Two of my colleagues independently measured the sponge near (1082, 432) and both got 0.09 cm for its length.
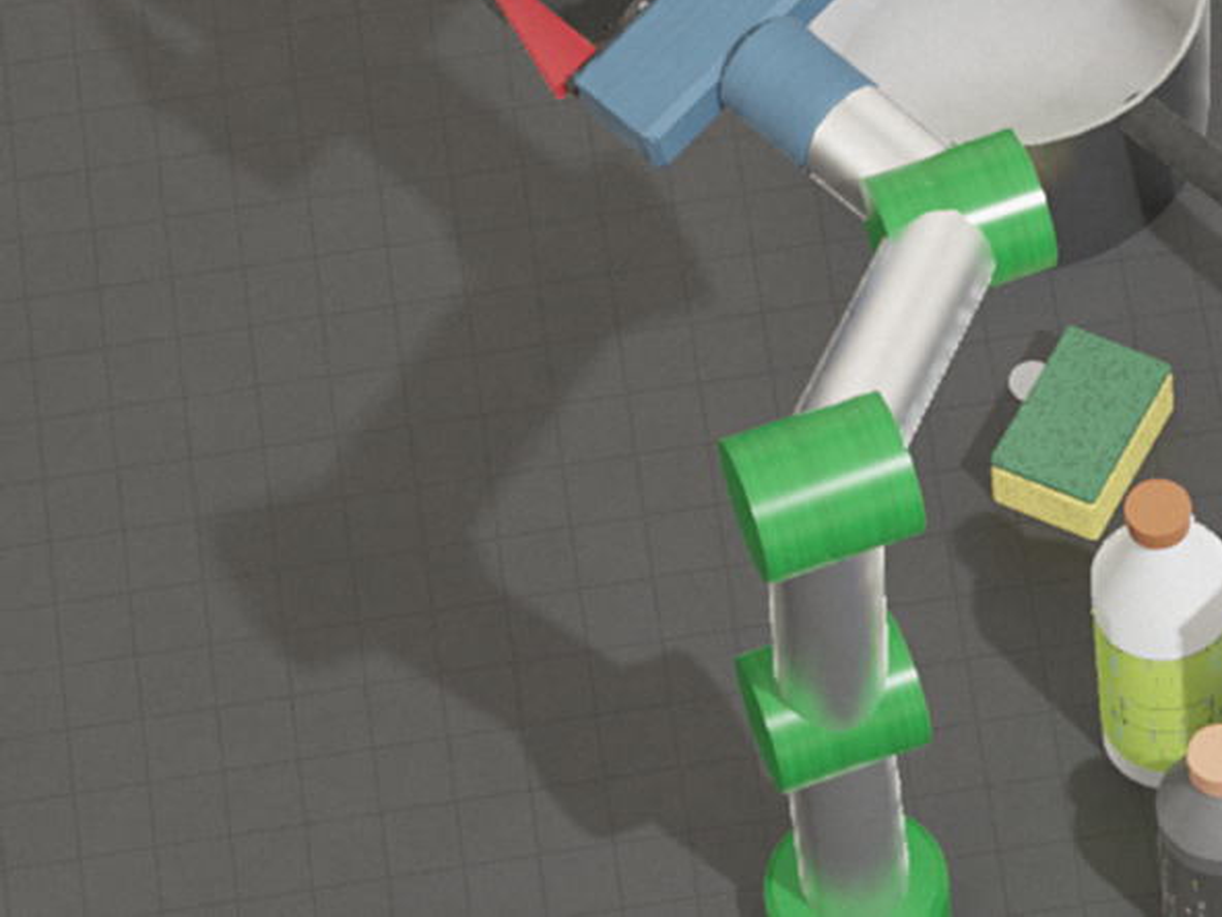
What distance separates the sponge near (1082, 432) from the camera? 4.13 meters
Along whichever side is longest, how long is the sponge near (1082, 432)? I think there's been a mix-up: it looks like 0.09 meters, not 0.09 cm.
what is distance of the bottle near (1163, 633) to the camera 3.95 meters
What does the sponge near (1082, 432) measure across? 0.06 meters
